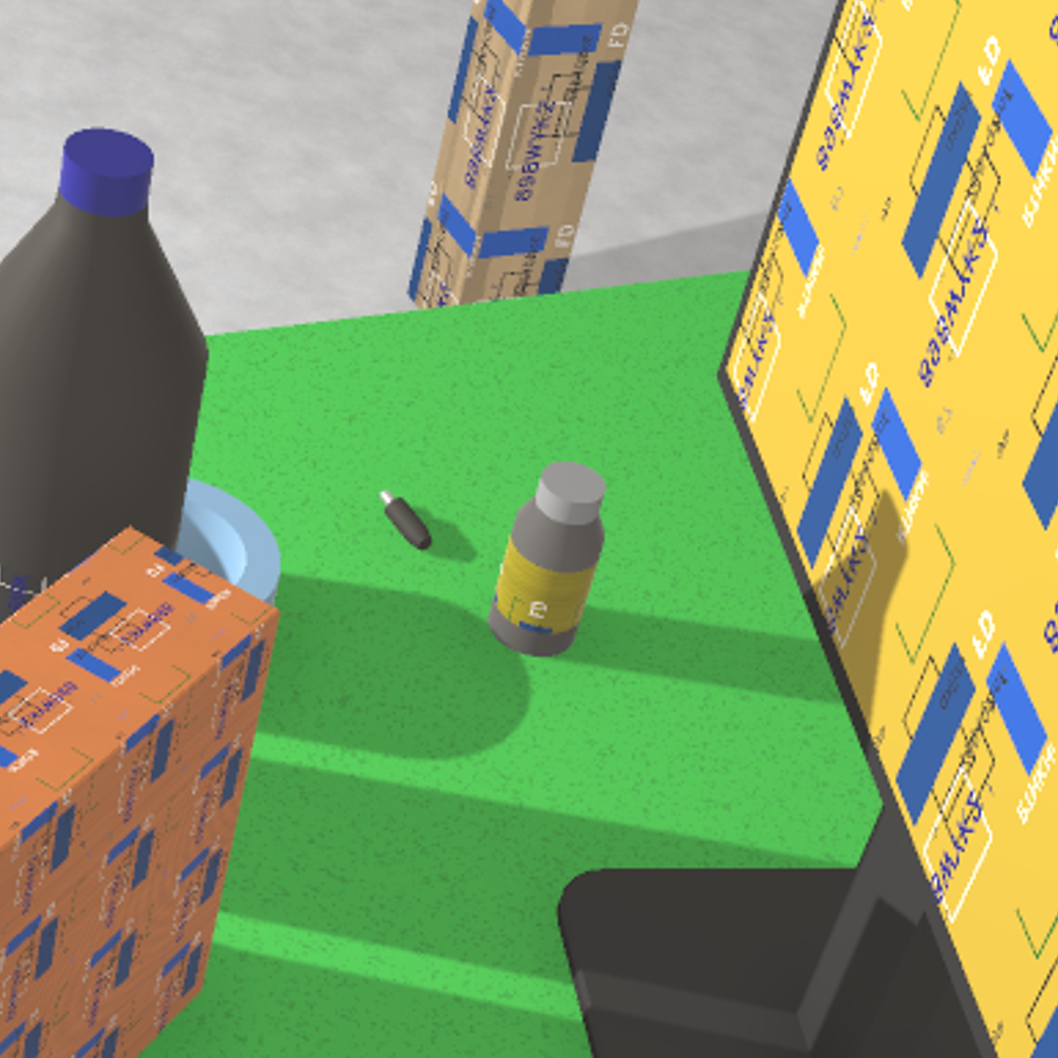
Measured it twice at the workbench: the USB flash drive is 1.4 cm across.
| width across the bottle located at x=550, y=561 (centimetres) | 4 |
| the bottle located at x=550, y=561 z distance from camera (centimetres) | 119.8 |
